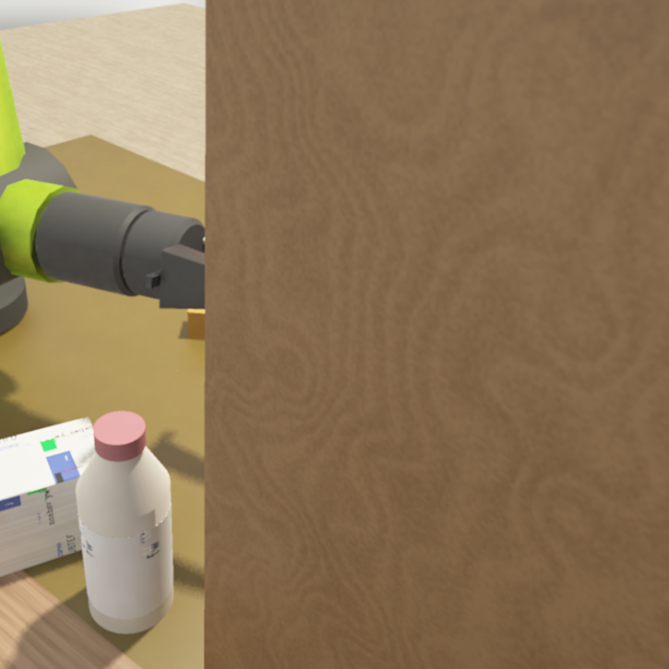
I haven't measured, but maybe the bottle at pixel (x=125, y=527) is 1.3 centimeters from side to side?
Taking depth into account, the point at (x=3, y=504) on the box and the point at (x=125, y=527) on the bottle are 10.4 centimeters apart.
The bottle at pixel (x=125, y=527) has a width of 5.5 centimeters.
